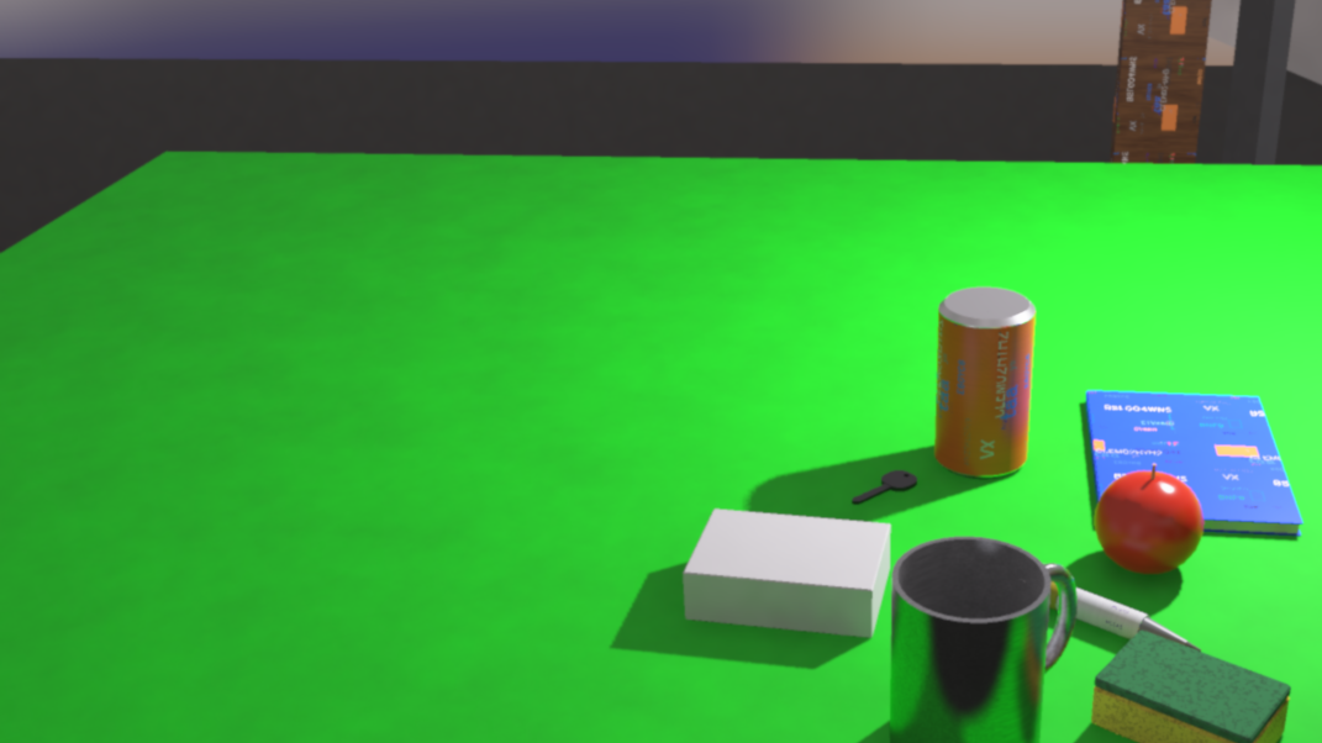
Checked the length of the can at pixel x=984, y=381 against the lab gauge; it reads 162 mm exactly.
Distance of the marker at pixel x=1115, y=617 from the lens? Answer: The camera is 1072 mm from the marker at pixel x=1115, y=617.
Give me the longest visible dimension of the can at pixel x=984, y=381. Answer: It's 162 mm, as stated.
